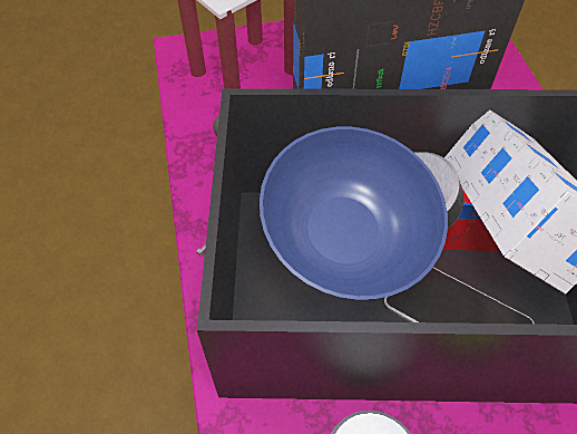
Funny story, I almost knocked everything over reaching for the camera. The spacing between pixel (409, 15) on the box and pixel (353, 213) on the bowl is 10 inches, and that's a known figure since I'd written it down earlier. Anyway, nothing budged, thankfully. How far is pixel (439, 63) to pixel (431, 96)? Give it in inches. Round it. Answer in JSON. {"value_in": 2}
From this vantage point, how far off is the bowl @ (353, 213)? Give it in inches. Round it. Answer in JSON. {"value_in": 29}
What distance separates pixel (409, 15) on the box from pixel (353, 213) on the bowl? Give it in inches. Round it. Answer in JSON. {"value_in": 10}
